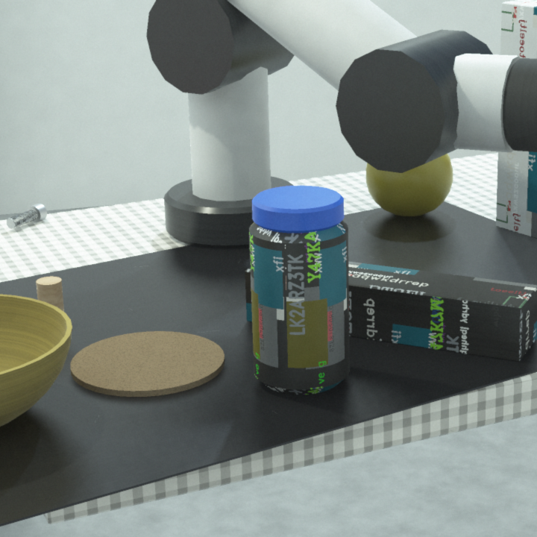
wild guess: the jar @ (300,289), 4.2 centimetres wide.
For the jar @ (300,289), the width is 6 centimetres.
